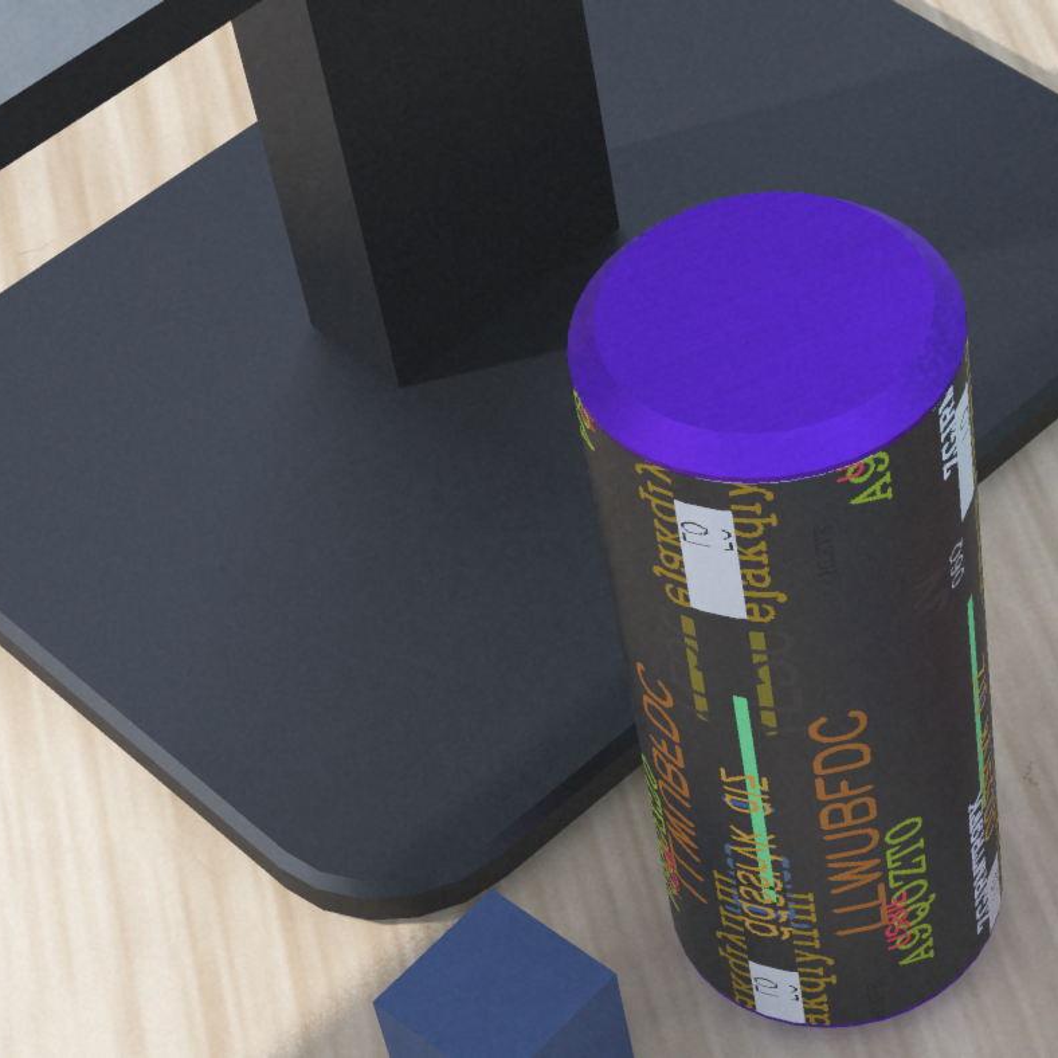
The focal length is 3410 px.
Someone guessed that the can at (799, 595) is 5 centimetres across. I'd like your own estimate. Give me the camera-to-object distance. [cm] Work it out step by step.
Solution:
Actual size ~ 5.1 cm
Endpoints: (617, 622), (983, 597)
Size in the image = sqrt((983 - 617)**2 + (622 - 597)**2) = 367 px
Depth = focal length * actual size / size in the image = 3410 * 5.1 / 367 = 47.4 cm
